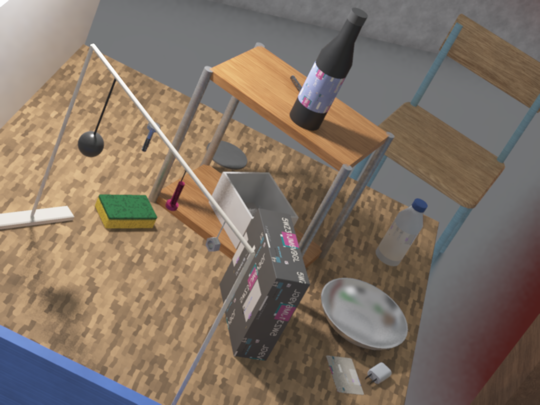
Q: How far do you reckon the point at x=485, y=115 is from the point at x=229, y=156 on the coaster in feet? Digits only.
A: 10.5
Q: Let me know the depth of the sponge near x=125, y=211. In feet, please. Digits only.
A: 6.6
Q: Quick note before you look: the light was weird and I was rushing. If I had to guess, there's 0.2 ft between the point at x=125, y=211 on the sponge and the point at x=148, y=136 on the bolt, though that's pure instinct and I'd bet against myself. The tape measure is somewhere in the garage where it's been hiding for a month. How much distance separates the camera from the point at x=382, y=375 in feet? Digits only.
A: 6.4
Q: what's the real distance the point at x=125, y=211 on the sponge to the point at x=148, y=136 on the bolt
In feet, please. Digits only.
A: 1.3
